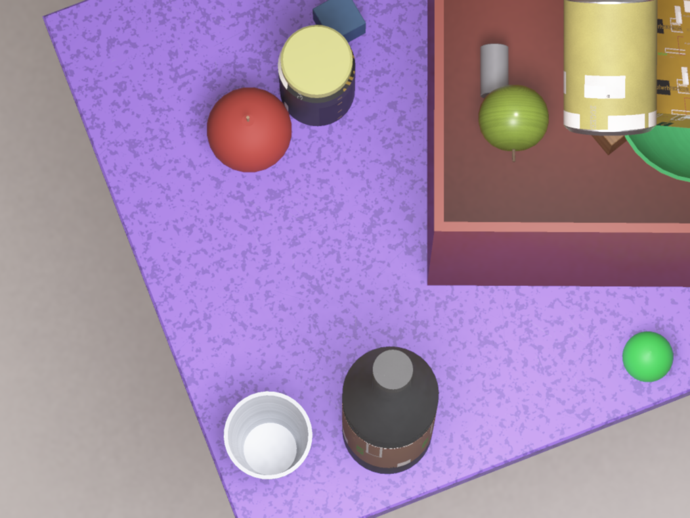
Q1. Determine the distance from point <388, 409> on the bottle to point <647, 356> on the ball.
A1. ~1 foot

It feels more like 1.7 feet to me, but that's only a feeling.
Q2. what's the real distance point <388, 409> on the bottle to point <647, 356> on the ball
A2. ~1 foot

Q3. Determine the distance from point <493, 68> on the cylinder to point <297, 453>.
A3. ~1.2 feet

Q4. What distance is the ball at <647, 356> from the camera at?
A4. ~8.8 feet

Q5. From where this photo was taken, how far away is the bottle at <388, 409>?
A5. ~8.1 feet

